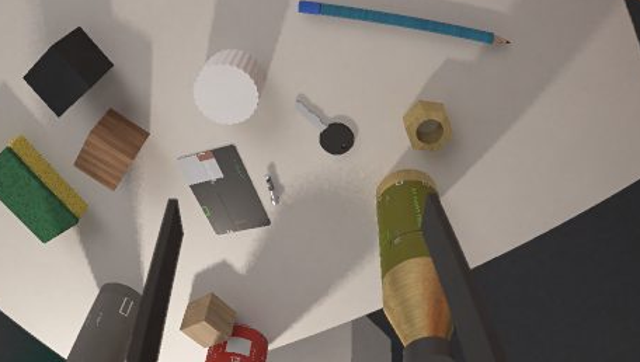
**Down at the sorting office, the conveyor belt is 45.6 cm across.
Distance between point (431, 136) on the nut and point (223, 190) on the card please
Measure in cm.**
It comes to 17.5 cm.

